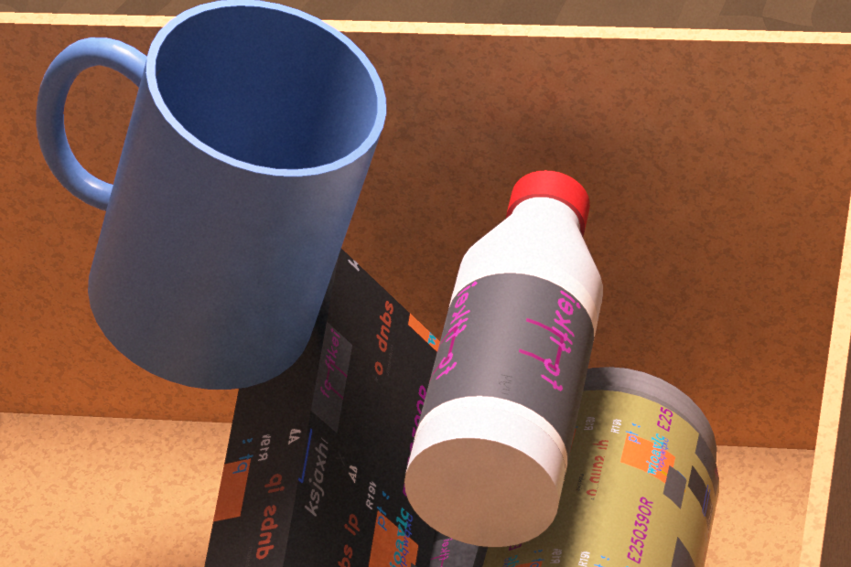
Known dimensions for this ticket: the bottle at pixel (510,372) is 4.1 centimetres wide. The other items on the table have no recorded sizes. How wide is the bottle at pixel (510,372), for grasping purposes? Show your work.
Actual size = 4.1 cm (your figure)
Answer: 4.1 cm
